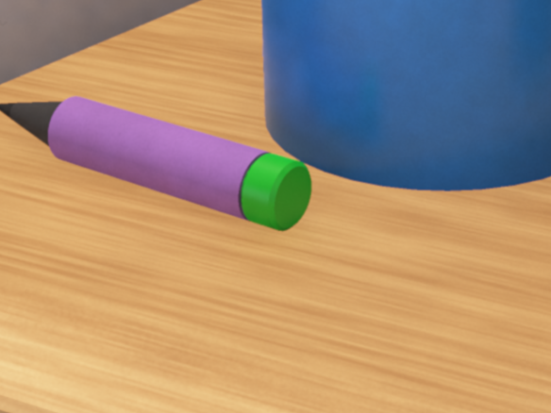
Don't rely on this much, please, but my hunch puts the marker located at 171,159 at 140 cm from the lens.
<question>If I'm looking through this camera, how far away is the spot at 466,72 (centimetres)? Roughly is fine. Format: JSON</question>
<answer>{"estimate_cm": 38}</answer>
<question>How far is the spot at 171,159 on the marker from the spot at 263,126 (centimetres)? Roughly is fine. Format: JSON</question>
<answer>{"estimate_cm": 5}</answer>
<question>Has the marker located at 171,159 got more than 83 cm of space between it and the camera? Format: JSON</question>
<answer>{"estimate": false}</answer>
